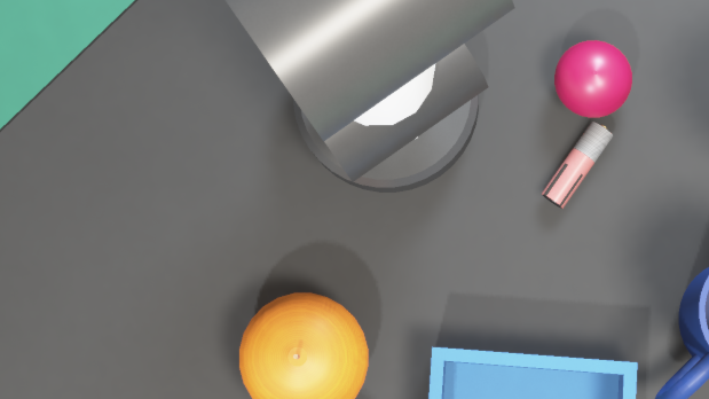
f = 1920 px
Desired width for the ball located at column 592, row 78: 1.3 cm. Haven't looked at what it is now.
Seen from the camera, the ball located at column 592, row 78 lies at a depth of 104.2 cm.
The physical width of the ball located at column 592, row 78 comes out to 4.1 cm.
